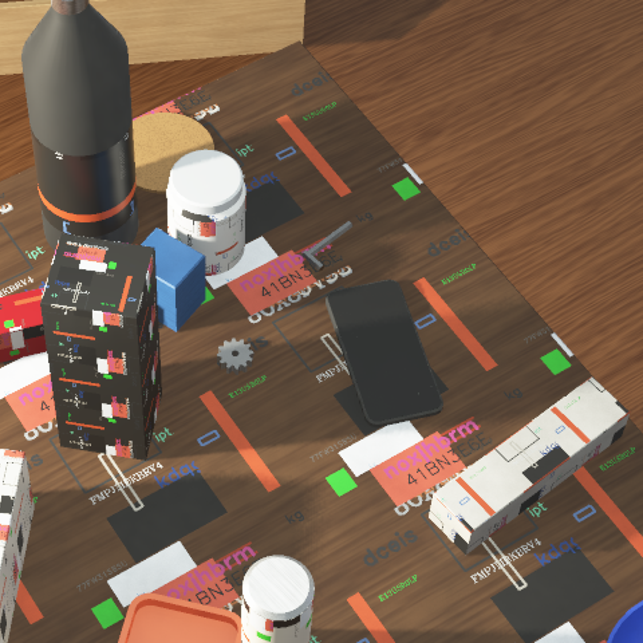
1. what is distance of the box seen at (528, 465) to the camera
1.51m
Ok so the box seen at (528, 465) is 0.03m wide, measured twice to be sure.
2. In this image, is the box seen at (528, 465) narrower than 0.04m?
Yep
